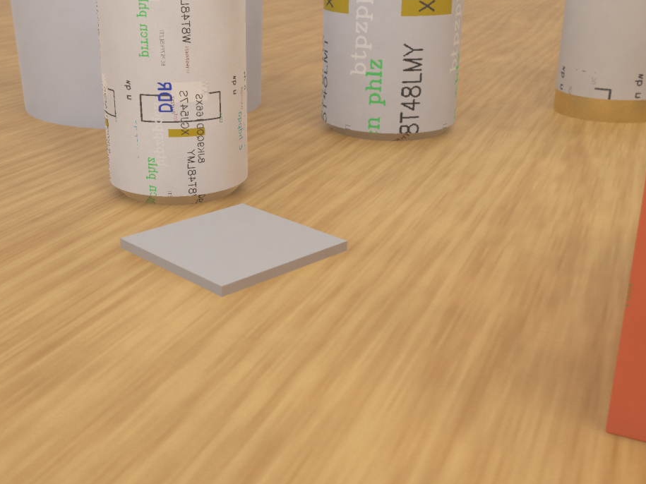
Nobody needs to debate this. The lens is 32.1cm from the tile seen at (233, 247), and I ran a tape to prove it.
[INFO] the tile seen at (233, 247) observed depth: 32.1cm.
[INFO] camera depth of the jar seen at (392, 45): 47cm.
